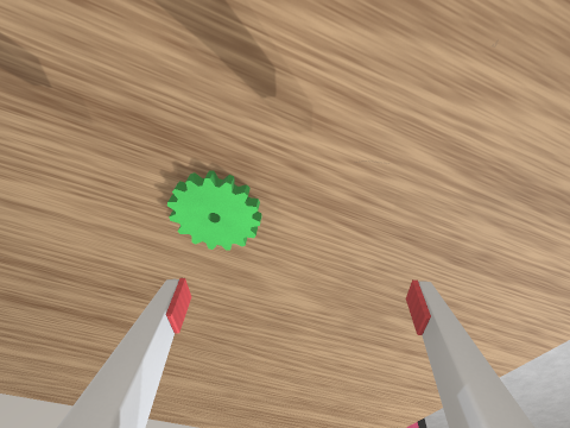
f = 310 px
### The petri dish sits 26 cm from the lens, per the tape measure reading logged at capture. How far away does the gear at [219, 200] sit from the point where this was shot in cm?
16.3

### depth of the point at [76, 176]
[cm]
17

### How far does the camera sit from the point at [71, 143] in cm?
15.7

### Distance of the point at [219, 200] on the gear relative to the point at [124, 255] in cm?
8.9

